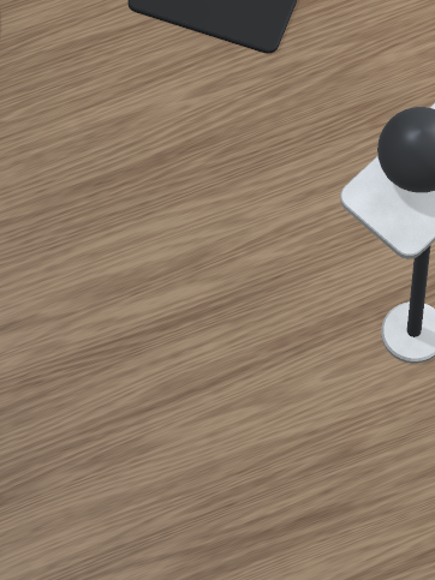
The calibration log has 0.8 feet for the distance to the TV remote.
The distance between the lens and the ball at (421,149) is 8.2 feet.
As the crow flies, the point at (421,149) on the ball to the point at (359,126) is 1.4 feet.
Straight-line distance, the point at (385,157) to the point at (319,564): 1.4 feet.
